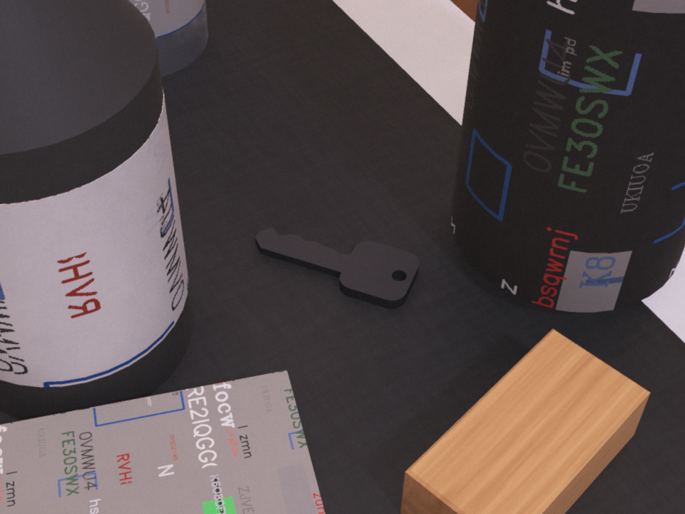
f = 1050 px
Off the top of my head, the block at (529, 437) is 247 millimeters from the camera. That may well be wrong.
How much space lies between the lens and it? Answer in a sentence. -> That's 226 millimeters.
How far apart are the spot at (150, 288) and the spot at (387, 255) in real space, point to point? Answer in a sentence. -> I'd say 74 millimeters.
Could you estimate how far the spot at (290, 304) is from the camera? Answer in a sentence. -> It's roughly 275 millimeters from the lens.
